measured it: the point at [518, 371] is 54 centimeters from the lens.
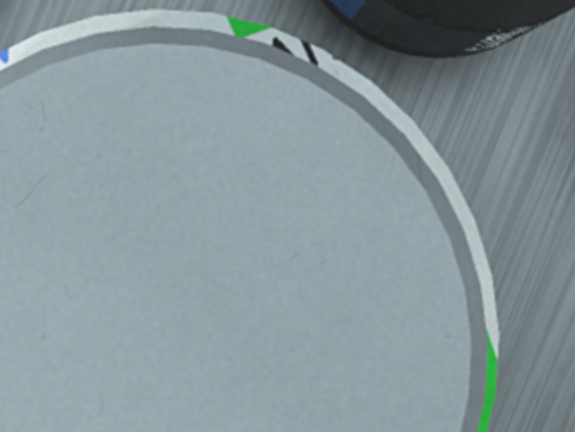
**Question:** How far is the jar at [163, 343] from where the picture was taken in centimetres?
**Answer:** around 38.7 cm

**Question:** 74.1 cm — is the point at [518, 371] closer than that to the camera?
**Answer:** yep

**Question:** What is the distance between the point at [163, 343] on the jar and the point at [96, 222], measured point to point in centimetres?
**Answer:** around 1.8 cm

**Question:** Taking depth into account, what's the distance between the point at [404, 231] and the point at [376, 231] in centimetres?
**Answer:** around 0.4 cm

